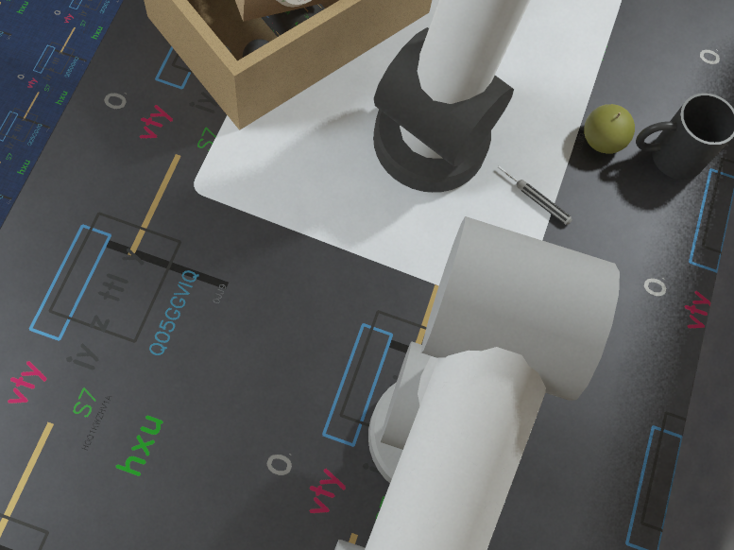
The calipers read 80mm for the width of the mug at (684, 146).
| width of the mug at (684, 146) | 80mm |
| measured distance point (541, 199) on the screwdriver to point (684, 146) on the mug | 209mm |
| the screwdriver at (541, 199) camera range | 1315mm |
